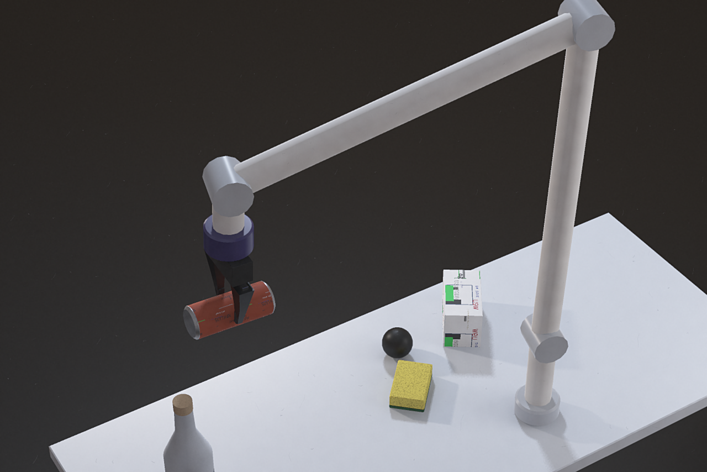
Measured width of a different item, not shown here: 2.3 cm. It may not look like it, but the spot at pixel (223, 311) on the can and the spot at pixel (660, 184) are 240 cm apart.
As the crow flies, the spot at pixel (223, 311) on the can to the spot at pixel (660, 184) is 240 cm.
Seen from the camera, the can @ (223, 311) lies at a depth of 231 cm.
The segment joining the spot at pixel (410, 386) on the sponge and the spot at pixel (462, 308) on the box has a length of 19 cm.
